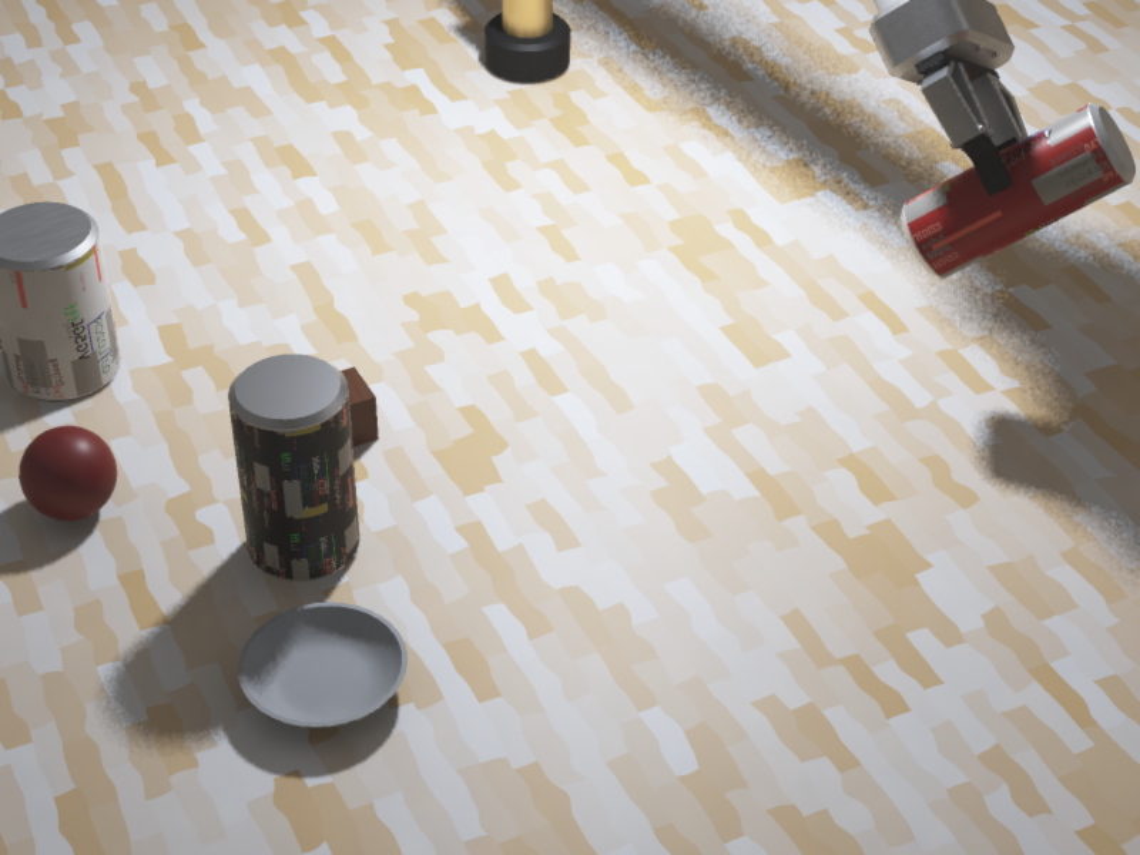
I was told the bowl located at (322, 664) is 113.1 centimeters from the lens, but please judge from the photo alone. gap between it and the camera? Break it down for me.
Actual span: about 9.1 cm
Edges: (238, 665), (406, 665)
Span in pixels = 406 - 238 = 168 px
Focal length: about 1900 px
Depth = focal length * actual span / span in pixels = 1900 * 9.1 / 168 = 102.9 cm
